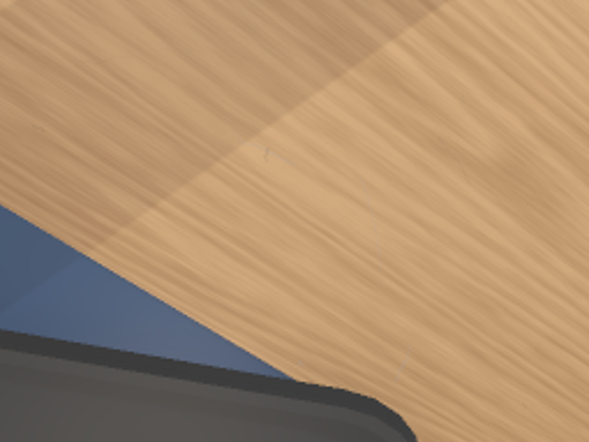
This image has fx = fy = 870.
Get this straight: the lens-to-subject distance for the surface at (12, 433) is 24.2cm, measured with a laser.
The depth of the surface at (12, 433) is 24.2cm.
